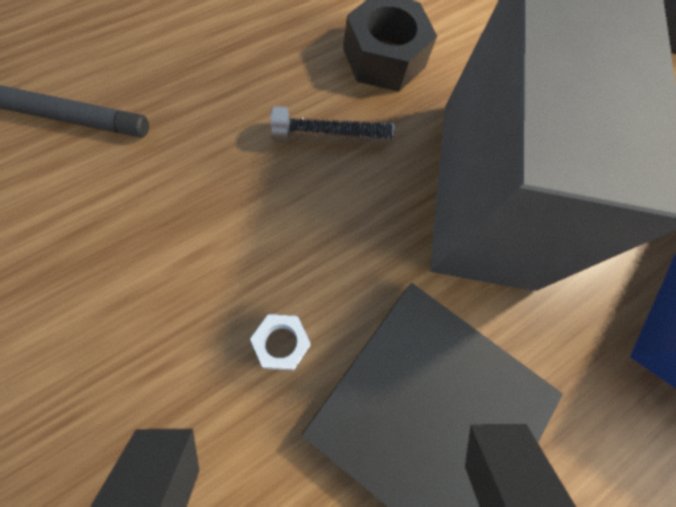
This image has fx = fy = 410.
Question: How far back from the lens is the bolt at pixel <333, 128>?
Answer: about 186 mm

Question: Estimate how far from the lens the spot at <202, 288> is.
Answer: about 168 mm

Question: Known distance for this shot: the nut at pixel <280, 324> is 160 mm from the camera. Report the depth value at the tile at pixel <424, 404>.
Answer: about 156 mm

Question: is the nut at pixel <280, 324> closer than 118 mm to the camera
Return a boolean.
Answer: false

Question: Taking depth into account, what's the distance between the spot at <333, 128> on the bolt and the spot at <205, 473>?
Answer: about 152 mm

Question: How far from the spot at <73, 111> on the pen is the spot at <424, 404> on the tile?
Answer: about 195 mm

